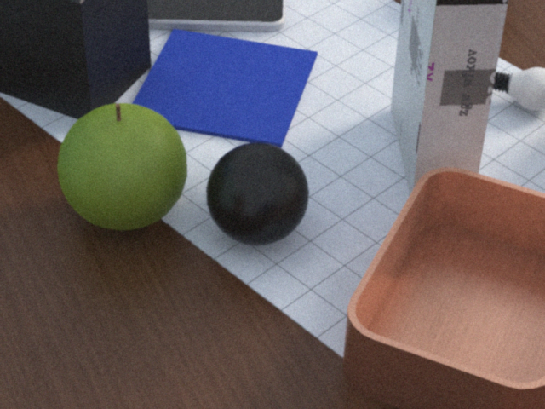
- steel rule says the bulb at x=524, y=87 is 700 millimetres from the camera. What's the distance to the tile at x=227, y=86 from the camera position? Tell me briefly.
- Depth: 722 millimetres.
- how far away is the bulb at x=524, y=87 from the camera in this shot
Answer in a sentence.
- The camera is 700 millimetres from the bulb at x=524, y=87.
